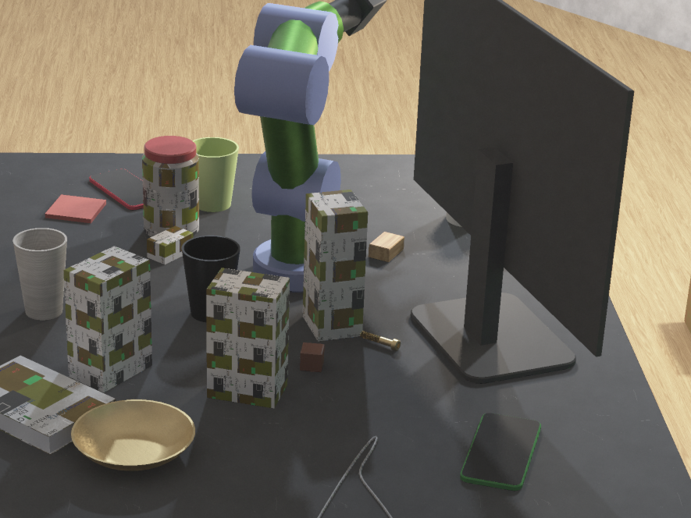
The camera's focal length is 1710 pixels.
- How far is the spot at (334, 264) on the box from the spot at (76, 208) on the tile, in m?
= 0.57
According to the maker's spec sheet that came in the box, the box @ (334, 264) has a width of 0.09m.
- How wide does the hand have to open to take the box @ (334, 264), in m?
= 0.09
